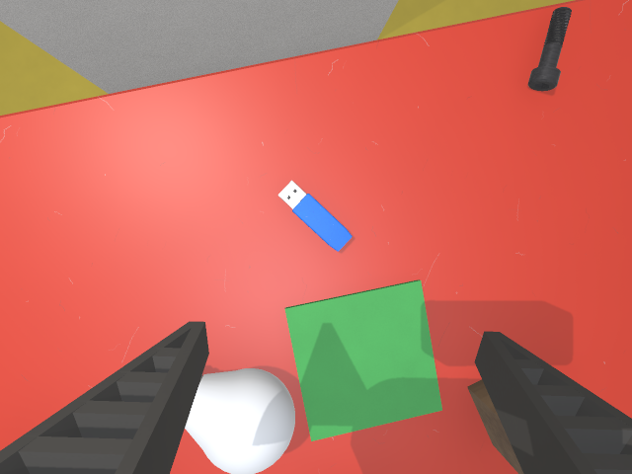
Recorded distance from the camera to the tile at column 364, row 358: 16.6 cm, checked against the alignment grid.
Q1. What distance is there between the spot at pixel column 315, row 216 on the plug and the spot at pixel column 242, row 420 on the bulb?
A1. The 3D distance between the spot at pixel column 315, row 216 on the plug and the spot at pixel column 242, row 420 on the bulb comes to 8.2 cm.

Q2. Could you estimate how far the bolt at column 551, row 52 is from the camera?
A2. Seen from the camera, the bolt at column 551, row 52 lies at a depth of 15.7 cm.

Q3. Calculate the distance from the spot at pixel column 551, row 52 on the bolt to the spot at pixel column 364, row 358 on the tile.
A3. A string stretched from the spot at pixel column 551, row 52 on the bolt to the spot at pixel column 364, row 358 on the tile would measure 15.6 cm.

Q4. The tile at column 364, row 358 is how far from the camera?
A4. The depth at the tile at column 364, row 358 is 16.6 cm.

